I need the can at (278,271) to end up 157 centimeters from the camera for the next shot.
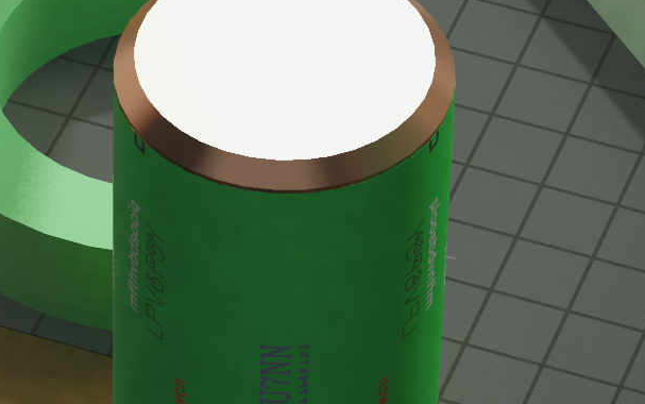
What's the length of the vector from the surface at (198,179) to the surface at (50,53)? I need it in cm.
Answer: 19.8 centimeters
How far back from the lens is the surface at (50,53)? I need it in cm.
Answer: 133.1 centimeters
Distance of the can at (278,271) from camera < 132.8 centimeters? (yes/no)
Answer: yes
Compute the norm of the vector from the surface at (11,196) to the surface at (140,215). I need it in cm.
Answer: 11.1 centimeters
